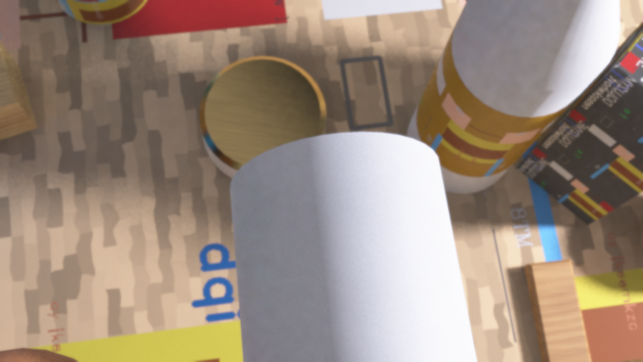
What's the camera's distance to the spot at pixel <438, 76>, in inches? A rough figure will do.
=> 18 inches
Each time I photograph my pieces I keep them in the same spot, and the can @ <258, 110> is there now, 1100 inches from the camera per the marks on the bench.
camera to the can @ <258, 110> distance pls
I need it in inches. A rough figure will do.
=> That 1100 inches doesn't fit this picture. I'd estimate 21 inches.
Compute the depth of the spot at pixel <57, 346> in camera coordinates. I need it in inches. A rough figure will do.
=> 20 inches
